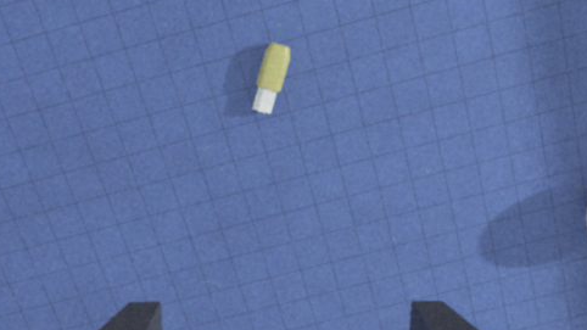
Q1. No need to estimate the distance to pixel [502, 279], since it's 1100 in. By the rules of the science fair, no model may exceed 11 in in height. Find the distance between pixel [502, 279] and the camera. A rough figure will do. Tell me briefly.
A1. 1100 in can't be right. It looks like about 16 in.

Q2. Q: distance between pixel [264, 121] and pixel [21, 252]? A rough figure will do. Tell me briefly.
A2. About 8 in, straight-line.

